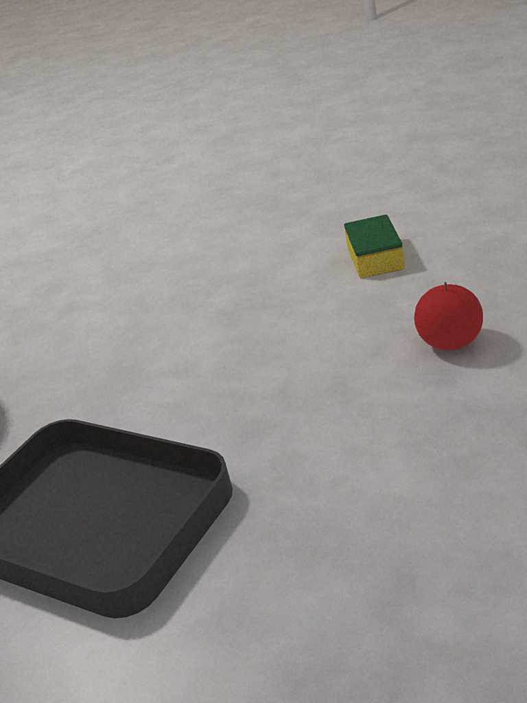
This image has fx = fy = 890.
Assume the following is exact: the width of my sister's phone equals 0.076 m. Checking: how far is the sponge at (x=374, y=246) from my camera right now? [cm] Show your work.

Real size: about 7.2 cm
Edge pixels: (349, 251), (400, 240)
Apparent size = sqrt((400 - 349)^2 + (251 - 240)^2) = 52 px
Depth = focal length * real size / apparent size = 890 * 7.2 / 52 = 123.2 cm
